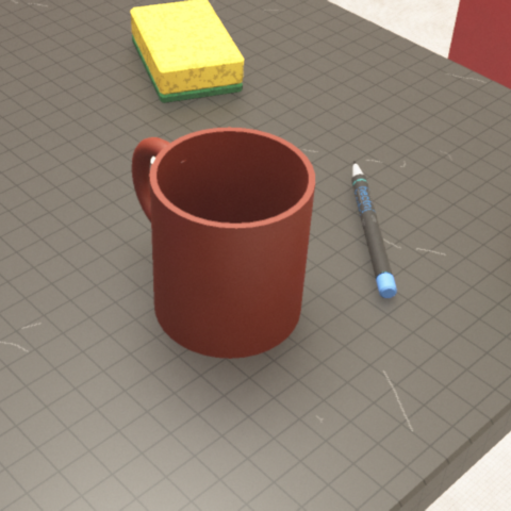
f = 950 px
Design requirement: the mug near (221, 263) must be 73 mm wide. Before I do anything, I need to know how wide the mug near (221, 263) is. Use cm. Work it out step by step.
Depth ≈ 43.9 cm
Edges: (153, 253), (308, 231)
Size in pixels = √((308 − 153)² + (253 − 231)²) = 157 px
Actual size = depth × size in pixels ÷ focal length = 43.9 × 157 ÷ 950 = 7.3 cm
